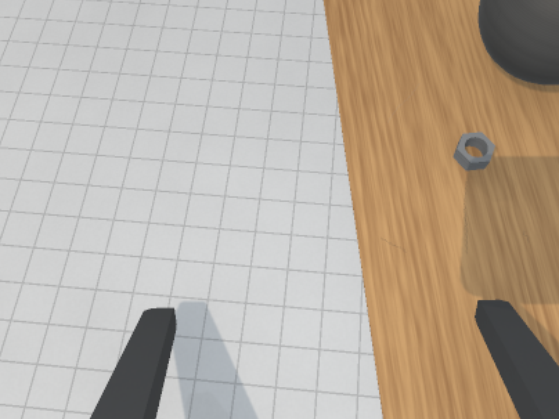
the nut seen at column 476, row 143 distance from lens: 0.154 m
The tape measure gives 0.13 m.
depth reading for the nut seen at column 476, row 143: 0.13 m
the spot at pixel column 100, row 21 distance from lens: 0.153 m
